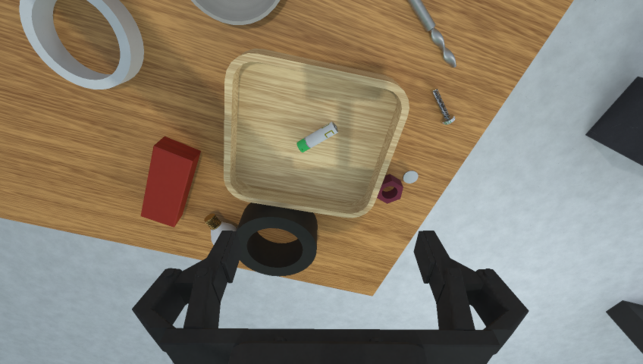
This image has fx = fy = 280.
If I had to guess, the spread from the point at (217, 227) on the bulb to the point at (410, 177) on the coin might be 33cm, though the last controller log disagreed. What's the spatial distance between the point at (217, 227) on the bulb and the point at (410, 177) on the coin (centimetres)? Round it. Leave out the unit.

27

